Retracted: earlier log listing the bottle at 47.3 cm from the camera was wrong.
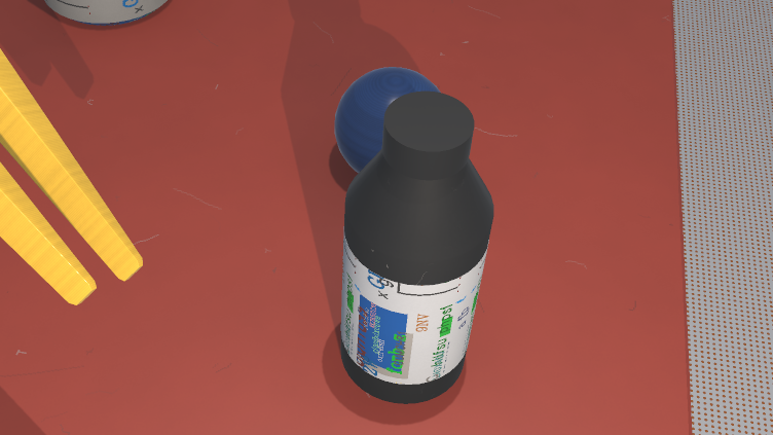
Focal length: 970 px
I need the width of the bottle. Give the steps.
Depth ≈ 35.2 cm
Endpoints: (343, 233), (485, 260)
Apparent size = √((485 - 343)² + (260 - 233)²) = 145 px
Actual size = depth · apparent size / focal length = 35.2 · 145 / 970 = 5.3 cm
